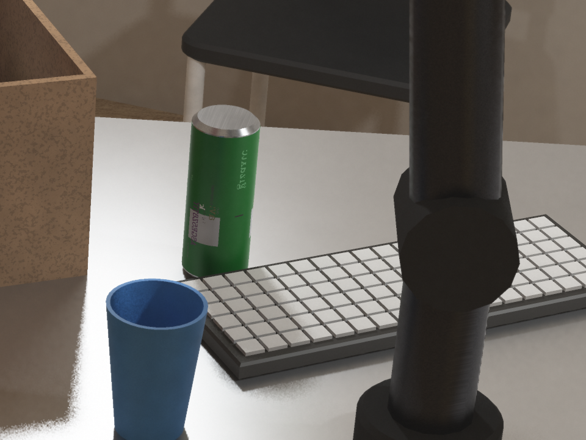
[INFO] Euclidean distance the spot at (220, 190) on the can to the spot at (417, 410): 0.3 m
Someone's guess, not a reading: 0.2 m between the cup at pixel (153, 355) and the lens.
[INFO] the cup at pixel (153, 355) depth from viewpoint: 1.5 m
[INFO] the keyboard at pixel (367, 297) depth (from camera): 1.7 m
